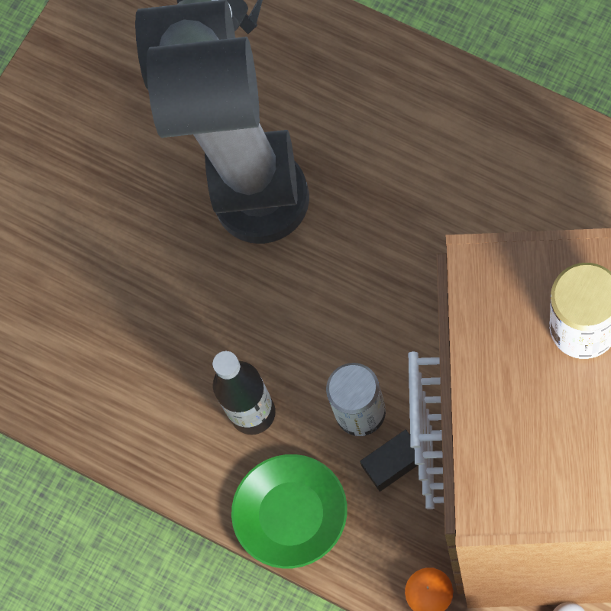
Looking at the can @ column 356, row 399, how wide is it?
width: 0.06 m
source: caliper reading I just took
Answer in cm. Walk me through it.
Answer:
Physical size ≈ 6.0 cm (given)
So the width is 6.0 cm.
